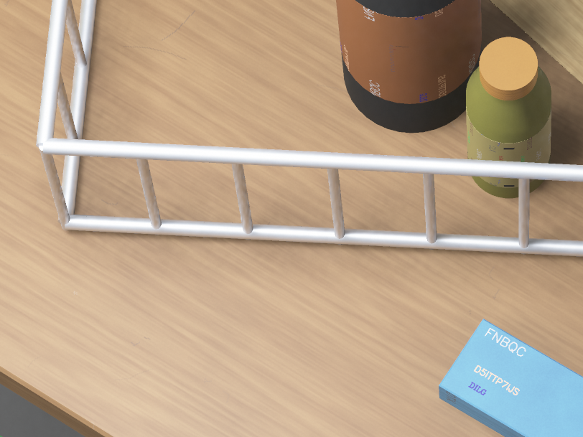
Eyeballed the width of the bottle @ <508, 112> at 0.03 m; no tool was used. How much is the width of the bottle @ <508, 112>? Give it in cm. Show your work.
Distance from the camera: about 206.7 cm
Edges: (466, 100), (551, 100)
Apparent size = 551 - 466 = 85 px
Focal length: about 3980 px
True size = distance from the camera * apparent size / focal length = 206.7 * 85 / 3980 = 4.4 cm
